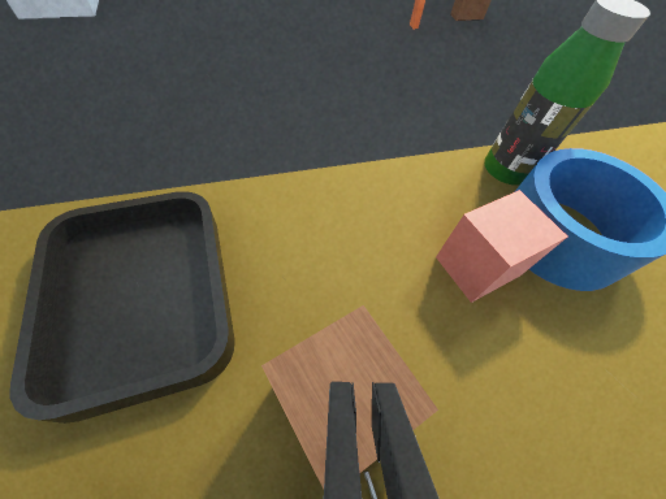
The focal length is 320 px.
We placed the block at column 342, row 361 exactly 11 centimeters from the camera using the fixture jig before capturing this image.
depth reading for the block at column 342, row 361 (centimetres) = 11
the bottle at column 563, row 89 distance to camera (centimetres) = 16.6
